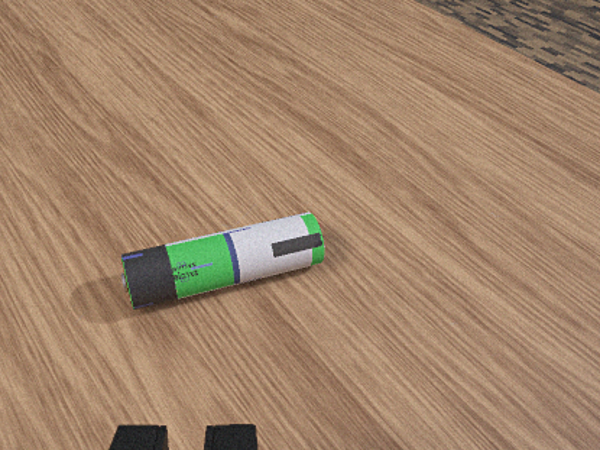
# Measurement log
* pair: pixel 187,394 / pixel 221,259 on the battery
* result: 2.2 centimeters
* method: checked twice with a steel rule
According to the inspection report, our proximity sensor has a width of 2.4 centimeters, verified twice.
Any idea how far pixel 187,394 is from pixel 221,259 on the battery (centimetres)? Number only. 2.2
